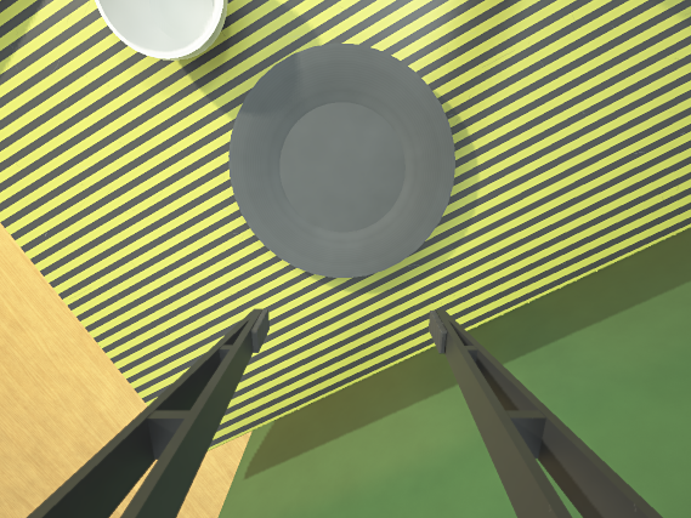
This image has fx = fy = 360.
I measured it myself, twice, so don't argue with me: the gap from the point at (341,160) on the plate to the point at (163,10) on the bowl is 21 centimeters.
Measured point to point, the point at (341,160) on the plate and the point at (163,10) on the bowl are 21 centimeters apart.
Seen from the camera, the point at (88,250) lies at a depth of 40 centimeters.
